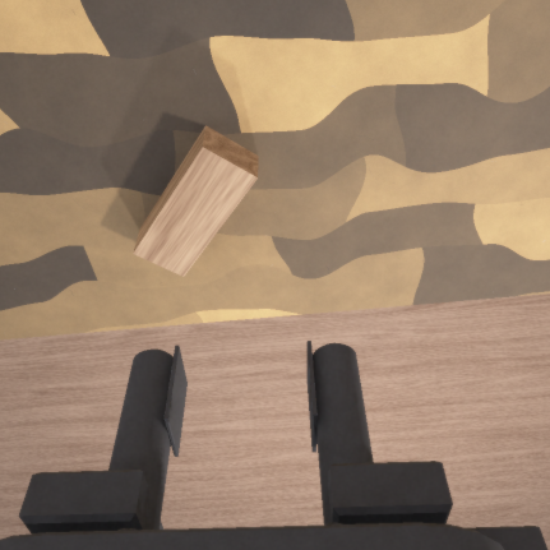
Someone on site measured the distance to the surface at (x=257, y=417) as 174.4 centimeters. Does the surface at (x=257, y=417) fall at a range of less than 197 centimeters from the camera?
Yes.
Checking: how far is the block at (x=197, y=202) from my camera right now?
~43.3 centimeters.
